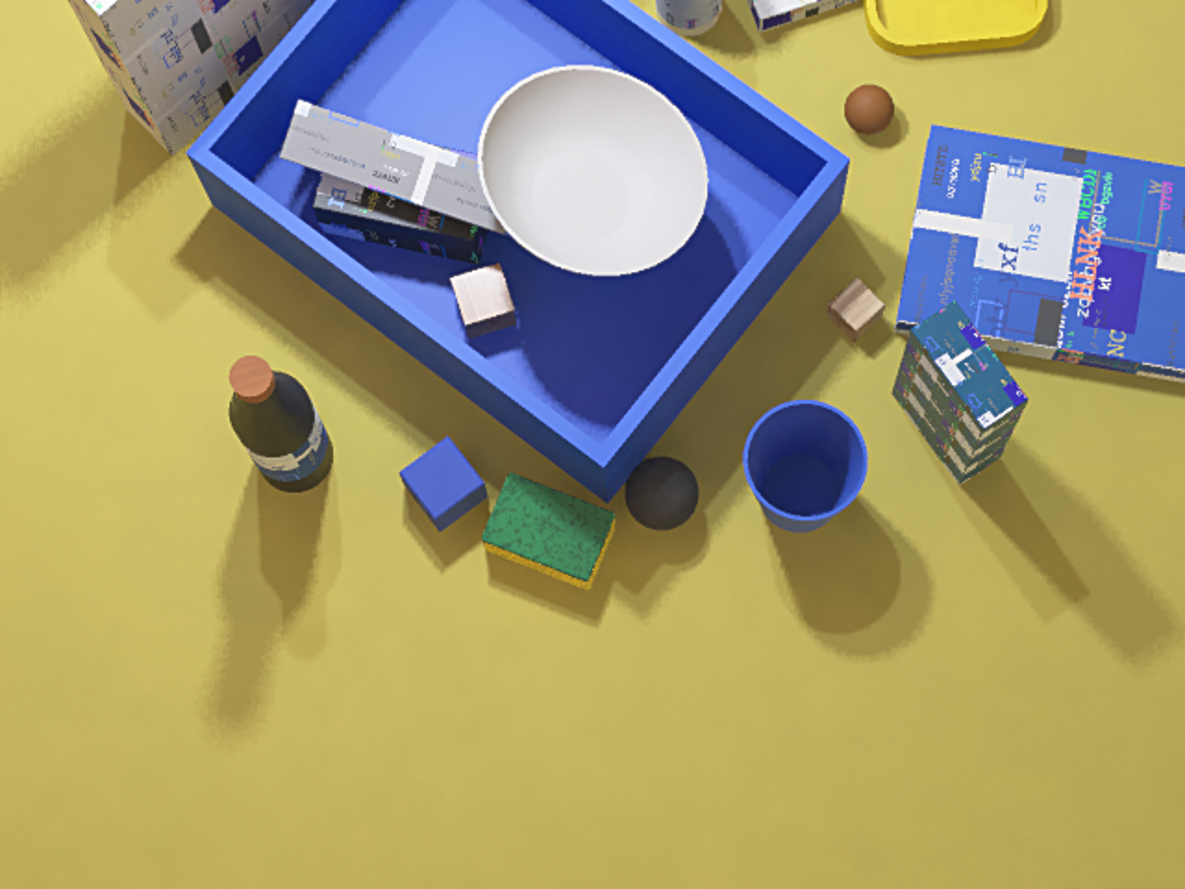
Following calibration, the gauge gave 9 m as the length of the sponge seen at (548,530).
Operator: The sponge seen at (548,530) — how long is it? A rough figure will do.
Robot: 9 m can't be right. It looks like about 9 cm.
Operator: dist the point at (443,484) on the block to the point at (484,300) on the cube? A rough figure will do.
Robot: The distance is about 15 cm.
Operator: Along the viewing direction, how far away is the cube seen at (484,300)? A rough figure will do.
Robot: 209 cm from the camera.
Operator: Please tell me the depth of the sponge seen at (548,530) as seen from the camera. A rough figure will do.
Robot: About 205 cm from the camera.
